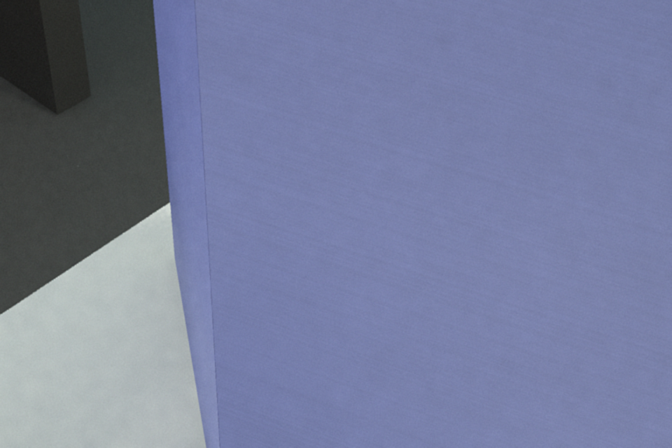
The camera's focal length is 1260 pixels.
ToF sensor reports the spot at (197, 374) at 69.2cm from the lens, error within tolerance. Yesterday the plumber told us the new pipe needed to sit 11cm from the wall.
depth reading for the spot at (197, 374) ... 69.2cm.
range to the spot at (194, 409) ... 71.1cm.
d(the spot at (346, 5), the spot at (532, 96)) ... 6cm.
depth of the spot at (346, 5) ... 36.6cm.
